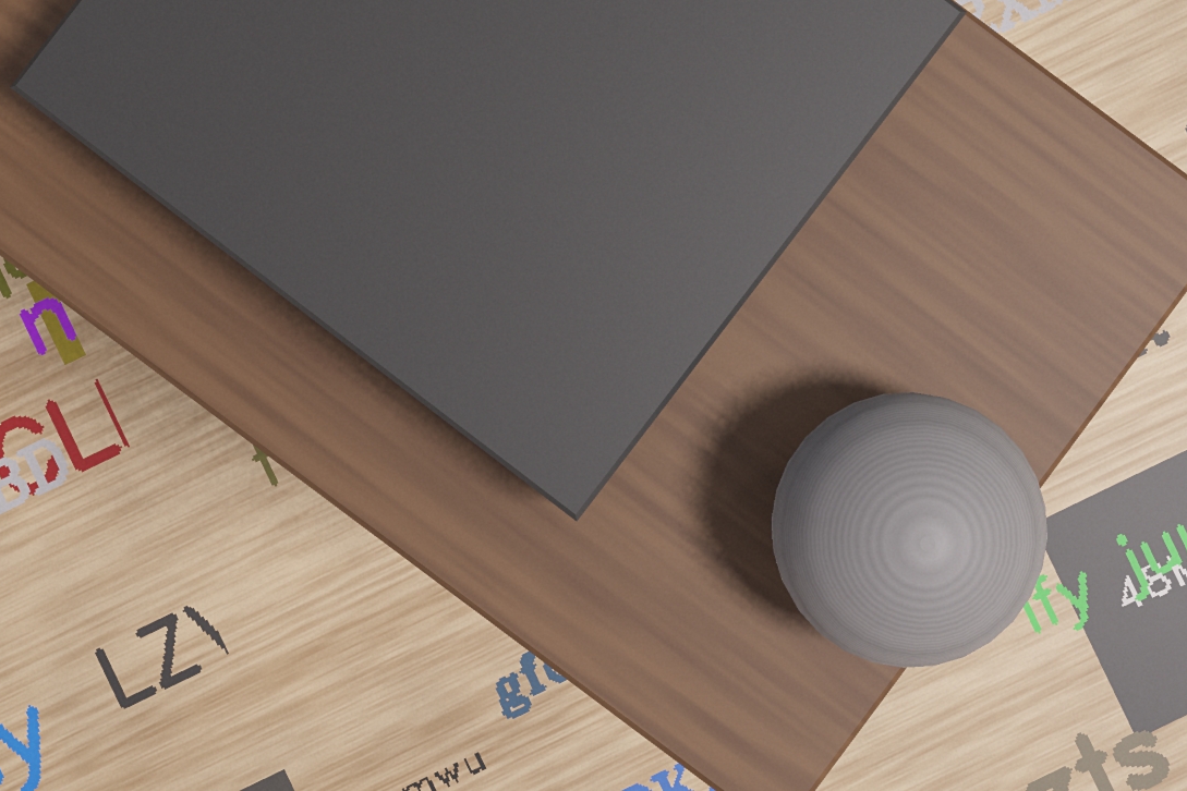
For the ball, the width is 1.5 in.
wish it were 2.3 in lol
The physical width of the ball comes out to 1.5 in.
